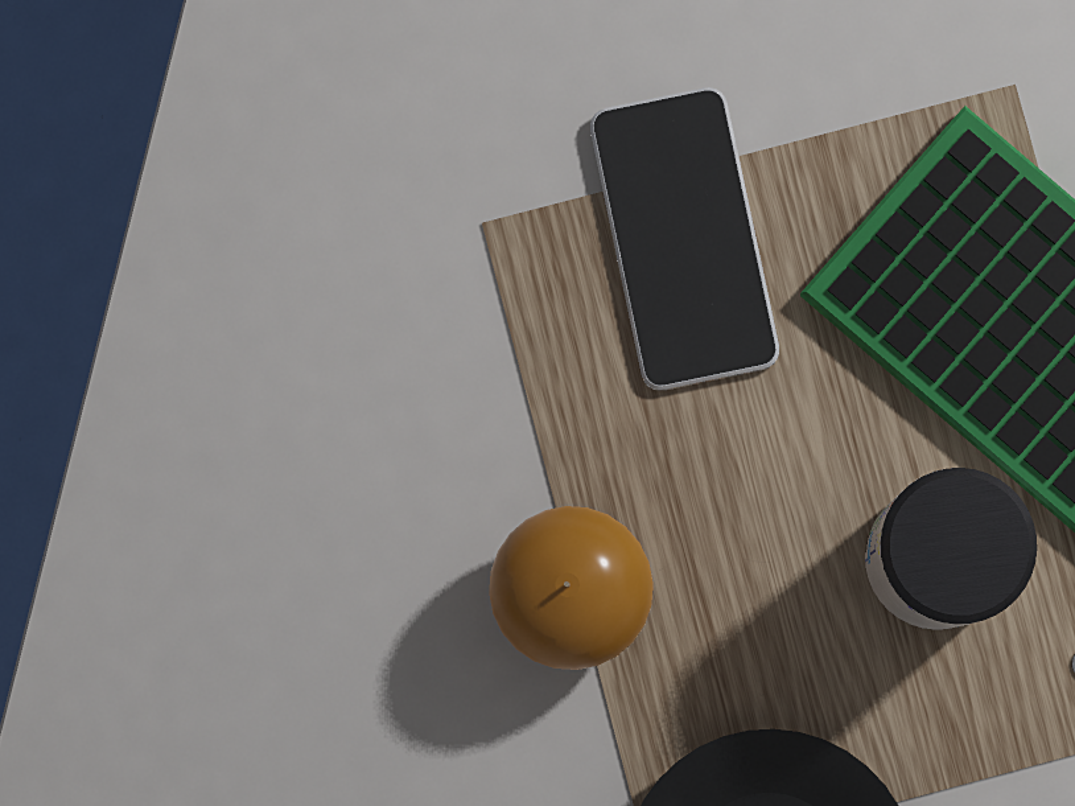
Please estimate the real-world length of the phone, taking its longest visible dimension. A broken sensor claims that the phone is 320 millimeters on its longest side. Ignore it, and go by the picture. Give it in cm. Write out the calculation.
Depth ≈ 123.1 cm
Endpoints: (655, 98), (714, 379)
Size in the image = √((714 − 655)² + (379 − 98)²) = 287 px
Focal length ≈ 2380 px
Actual size = depth × size in the image ÷ focal length = 123.1 × 287 ÷ 2380 = 14.8 cm
